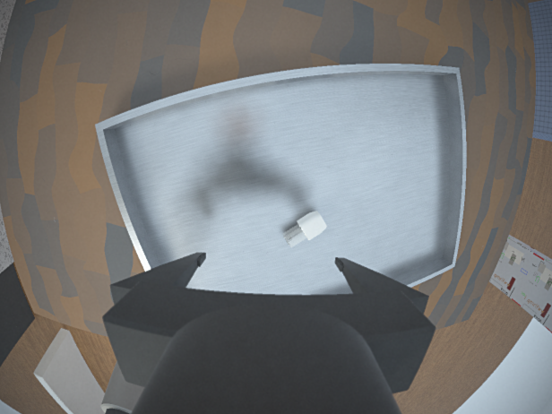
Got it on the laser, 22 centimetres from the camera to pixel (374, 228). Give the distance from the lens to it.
22 centimetres.
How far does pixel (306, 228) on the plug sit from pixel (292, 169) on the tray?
About 4.8 centimetres.
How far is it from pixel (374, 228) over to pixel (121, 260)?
About 24.1 centimetres.
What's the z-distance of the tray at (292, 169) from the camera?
About 19.1 centimetres.
